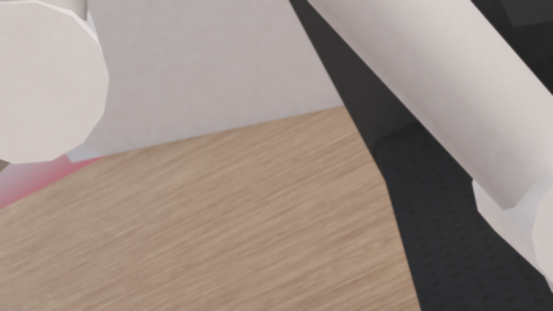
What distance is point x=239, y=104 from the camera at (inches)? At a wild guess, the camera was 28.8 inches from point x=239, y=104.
roughly 179.4 inches
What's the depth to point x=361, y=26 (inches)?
roughly 21.8 inches
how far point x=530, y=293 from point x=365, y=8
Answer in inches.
roughly 17.7 inches
